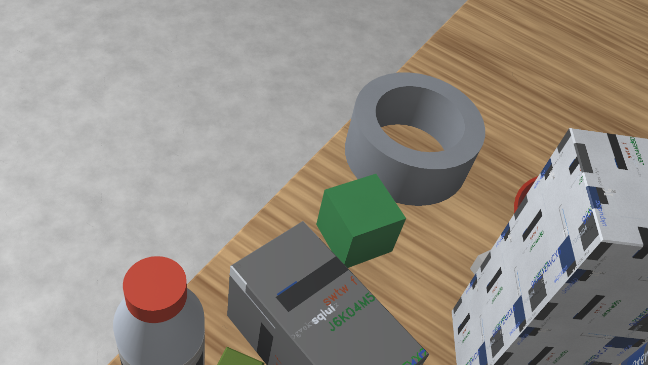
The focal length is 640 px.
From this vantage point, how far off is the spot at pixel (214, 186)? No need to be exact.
The camera is separated from the spot at pixel (214, 186) by 153 cm.
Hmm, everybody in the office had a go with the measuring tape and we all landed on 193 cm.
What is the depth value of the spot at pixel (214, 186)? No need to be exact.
The spot at pixel (214, 186) has a depth from the camera of 193 cm.
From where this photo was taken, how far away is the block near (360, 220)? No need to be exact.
The range from the camera to the block near (360, 220) is 58 cm.
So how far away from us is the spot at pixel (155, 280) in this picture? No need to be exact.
The spot at pixel (155, 280) is at a depth of 39 cm.
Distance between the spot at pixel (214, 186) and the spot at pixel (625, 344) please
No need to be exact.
As the crow flies, the spot at pixel (214, 186) to the spot at pixel (625, 344) is 159 cm.
